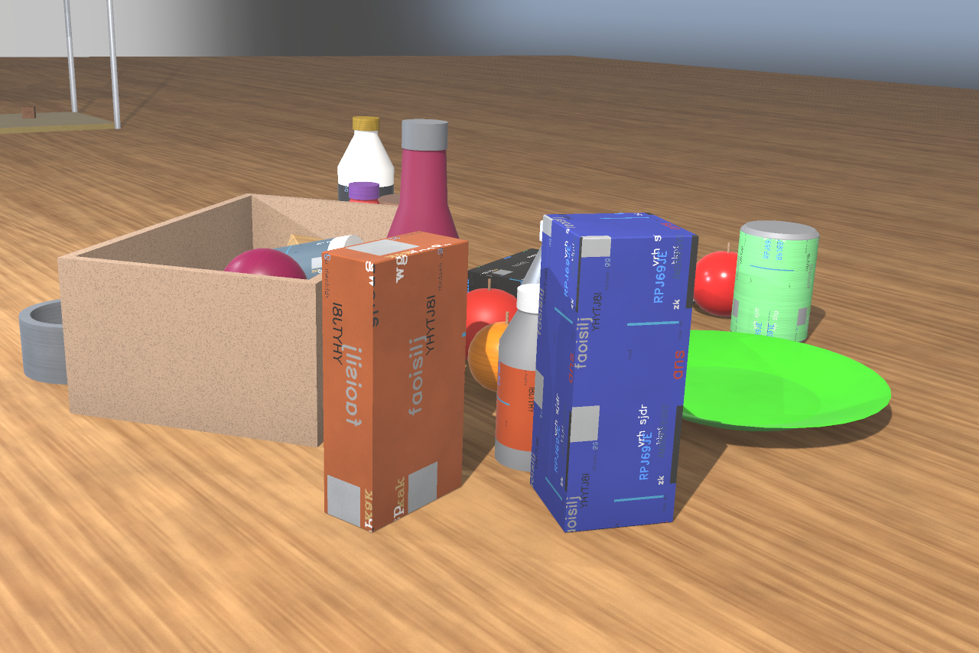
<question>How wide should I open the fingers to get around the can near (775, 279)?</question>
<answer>About 7.2 centimeters.</answer>
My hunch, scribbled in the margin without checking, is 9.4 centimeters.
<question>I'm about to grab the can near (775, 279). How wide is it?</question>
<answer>About 7.2 centimeters.</answer>
